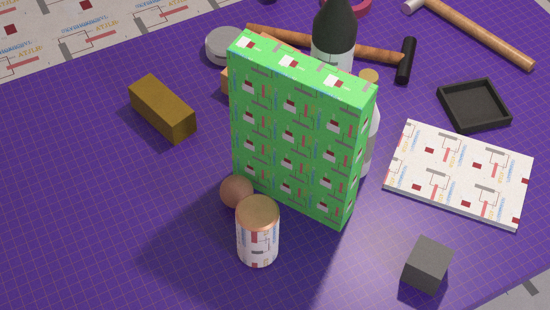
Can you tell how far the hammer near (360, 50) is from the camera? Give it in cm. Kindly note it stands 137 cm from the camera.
137

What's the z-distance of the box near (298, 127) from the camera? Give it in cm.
100

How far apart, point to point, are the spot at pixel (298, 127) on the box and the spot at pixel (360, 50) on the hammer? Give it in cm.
42

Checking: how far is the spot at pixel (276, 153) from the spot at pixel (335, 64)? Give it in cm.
22

